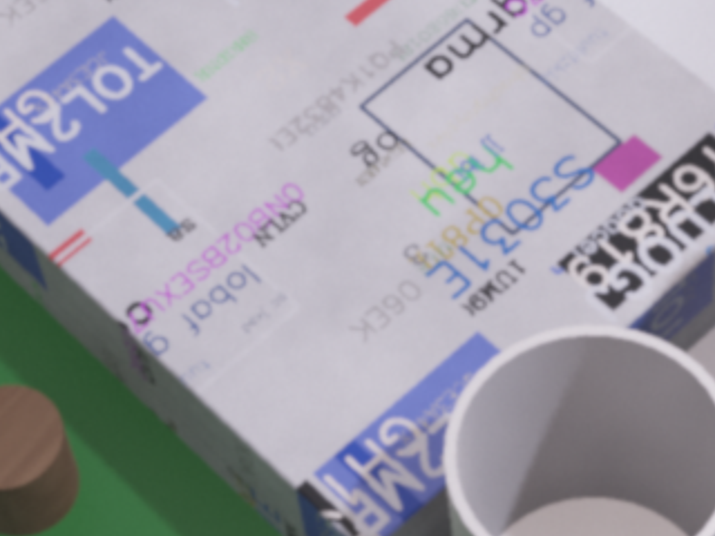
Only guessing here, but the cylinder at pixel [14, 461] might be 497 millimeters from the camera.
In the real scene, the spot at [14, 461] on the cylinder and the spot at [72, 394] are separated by 56 millimeters, point to point.
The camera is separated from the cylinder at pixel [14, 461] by 902 millimeters.
